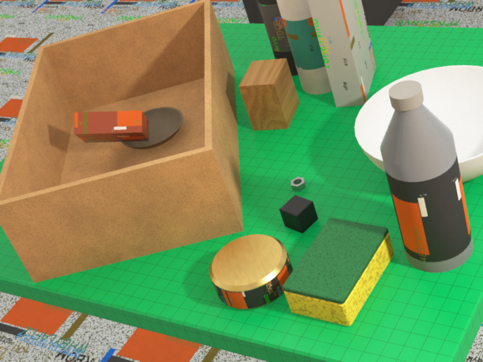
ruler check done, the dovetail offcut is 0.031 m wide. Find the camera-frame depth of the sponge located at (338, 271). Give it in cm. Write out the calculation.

Actual span ≈ 7.7 cm
Edges: (307, 250), (372, 289)
Apparent span = √((372 − 307)² + (289 − 250)²) = 76 px
Focal length ≈ 910 px
Distance from the camera = focal length × actual span / apparent span = 910 × 7.7 / 76 = 92.2 cm
